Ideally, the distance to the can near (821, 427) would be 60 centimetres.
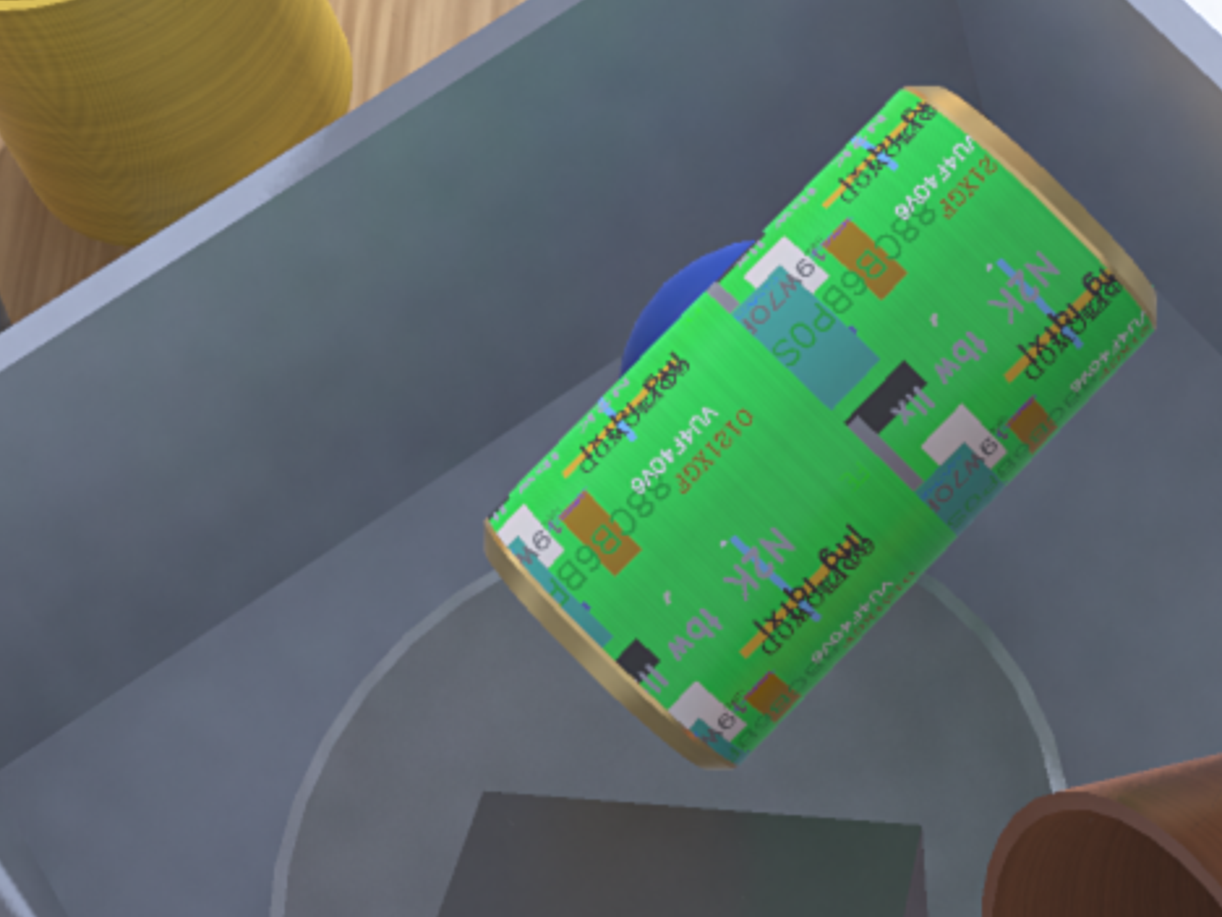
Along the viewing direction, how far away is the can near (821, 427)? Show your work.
Real span ≈ 6.4 cm
Edges: (694, 302), (946, 546)
Apparent span = √((946 − 694)² + (546 − 302)²) = 351 px
Focal length ≈ 3290 px
Depth = focal length × real span / apparent span = 3290 × 6.4 / 351 = 60.0 cm
